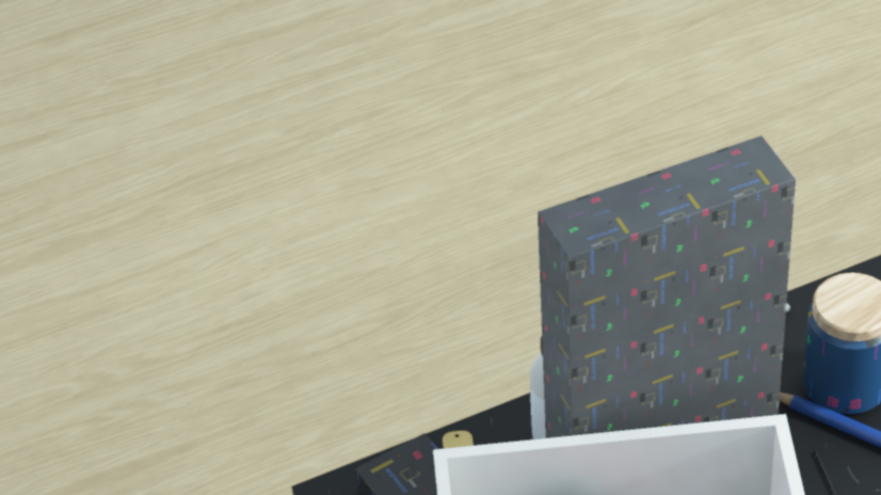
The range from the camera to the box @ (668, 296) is 1.96 m.
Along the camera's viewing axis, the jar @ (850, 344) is 2.12 m out.
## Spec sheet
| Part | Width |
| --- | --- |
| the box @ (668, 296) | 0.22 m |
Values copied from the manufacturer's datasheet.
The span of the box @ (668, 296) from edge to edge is 0.22 m.
